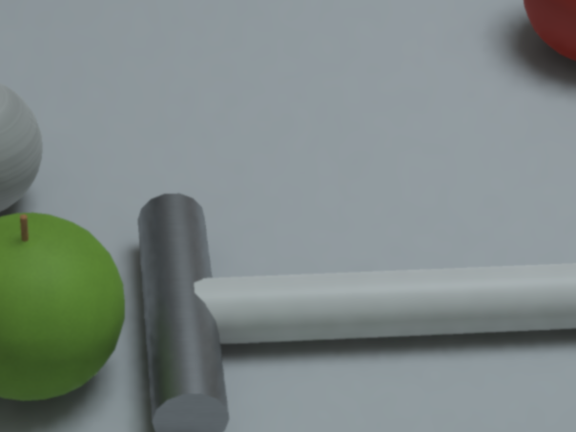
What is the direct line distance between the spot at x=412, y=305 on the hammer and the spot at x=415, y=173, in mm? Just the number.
110
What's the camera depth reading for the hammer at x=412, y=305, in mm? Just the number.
600
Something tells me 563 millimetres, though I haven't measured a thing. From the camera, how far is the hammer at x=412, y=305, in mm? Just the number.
600
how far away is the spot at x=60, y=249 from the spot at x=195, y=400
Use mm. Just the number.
70
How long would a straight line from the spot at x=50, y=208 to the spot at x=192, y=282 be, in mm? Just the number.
98
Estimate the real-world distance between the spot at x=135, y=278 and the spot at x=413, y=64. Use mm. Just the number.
199
